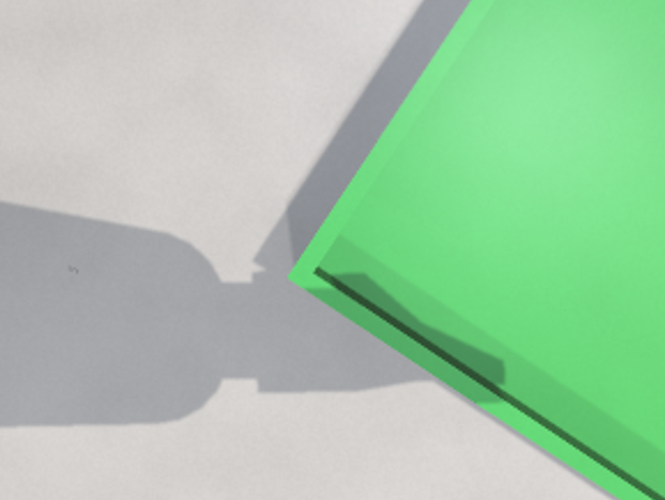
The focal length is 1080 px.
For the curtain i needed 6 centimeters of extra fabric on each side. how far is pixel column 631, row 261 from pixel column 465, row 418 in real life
4.8 centimeters.
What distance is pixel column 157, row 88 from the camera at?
22.7 centimeters.
